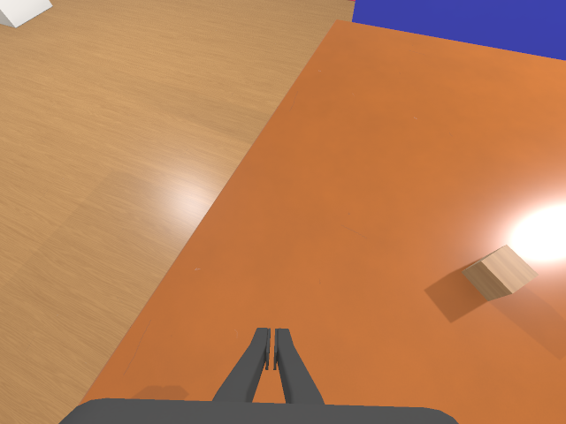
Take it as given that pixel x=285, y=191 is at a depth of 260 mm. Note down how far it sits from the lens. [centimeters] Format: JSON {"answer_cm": 26}
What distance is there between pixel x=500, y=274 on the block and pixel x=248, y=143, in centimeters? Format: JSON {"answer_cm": 101.7}
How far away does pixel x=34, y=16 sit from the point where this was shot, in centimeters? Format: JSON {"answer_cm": 170.9}
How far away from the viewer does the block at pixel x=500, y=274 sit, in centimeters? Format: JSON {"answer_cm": 18.7}
